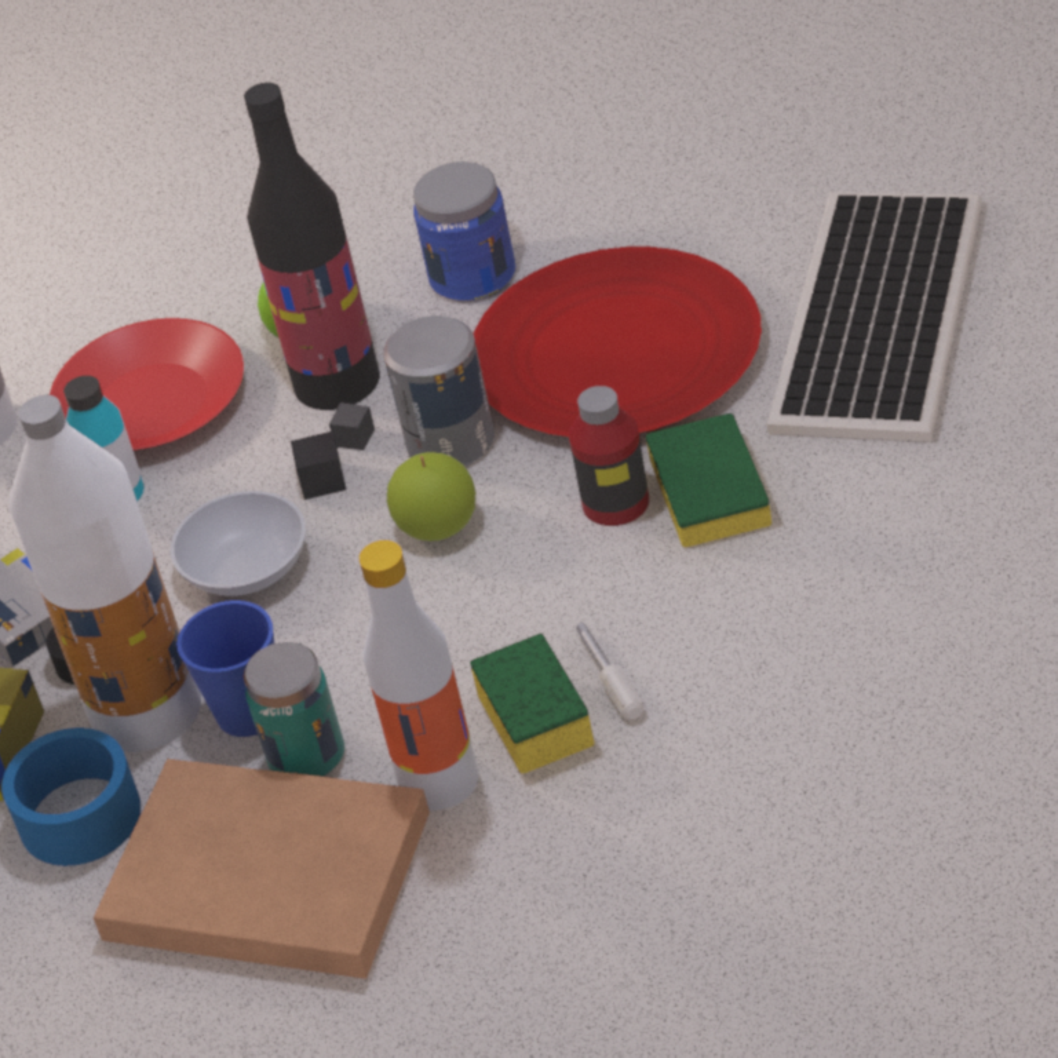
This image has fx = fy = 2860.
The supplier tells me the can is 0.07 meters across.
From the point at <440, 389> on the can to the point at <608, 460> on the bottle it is 0.15 meters.
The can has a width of 0.07 meters.
